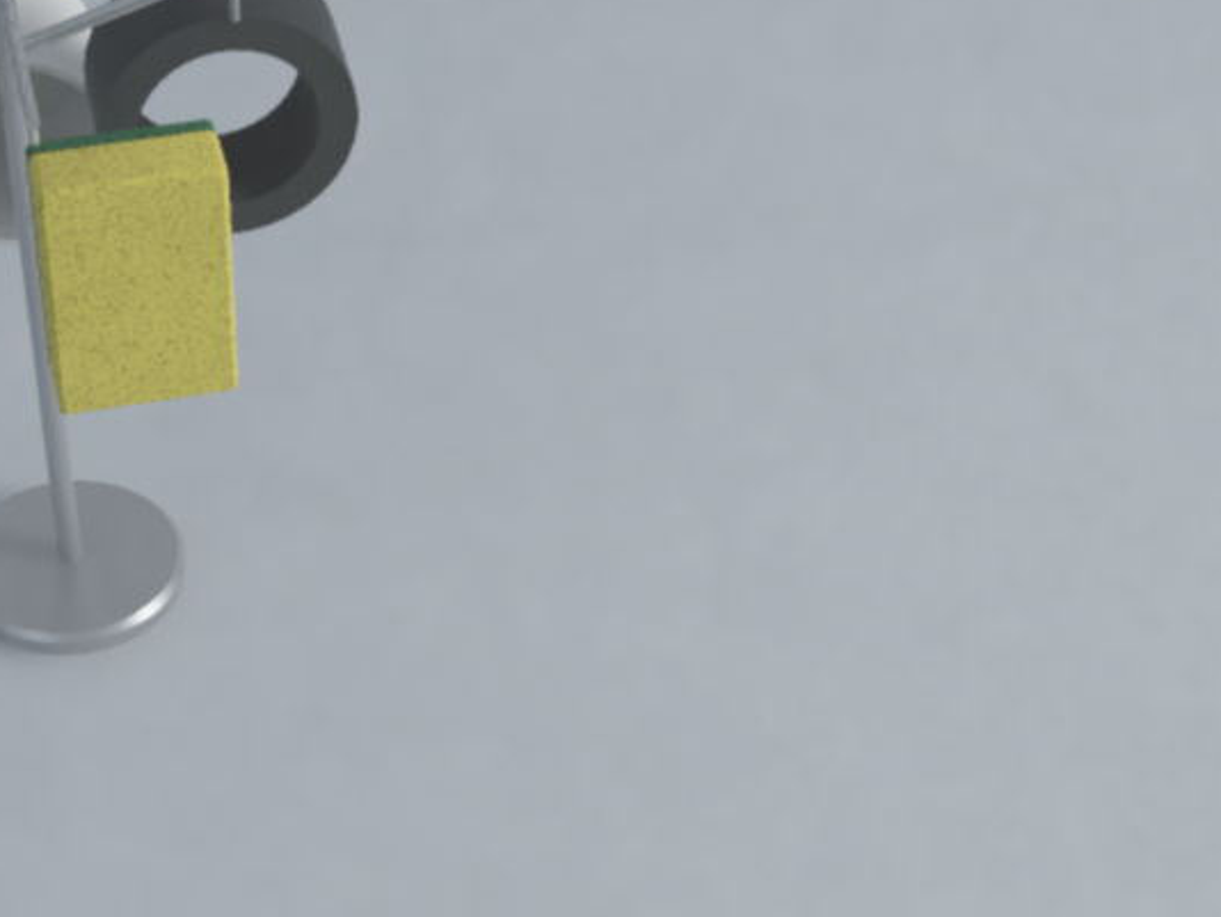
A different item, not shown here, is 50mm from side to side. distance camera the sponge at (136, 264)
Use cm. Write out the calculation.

Real size ≈ 7.0 cm
Opposite edges: (39, 277), (230, 256)
Apparent size = √((230 - 39)² + (277 - 256)²) = 192 px
Focal length ≈ 3000 px
Depth = focal length × real size / apparent size = 3000 × 7.0 / 192 = 109.4 cm
